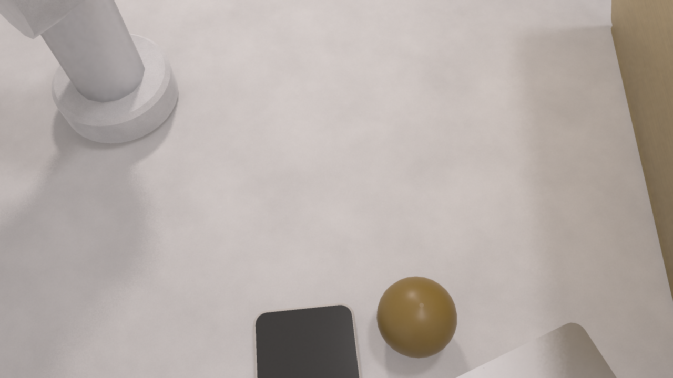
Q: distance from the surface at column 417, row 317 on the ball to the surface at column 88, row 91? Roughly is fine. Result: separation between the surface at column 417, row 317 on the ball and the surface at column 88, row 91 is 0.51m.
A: 0.51m
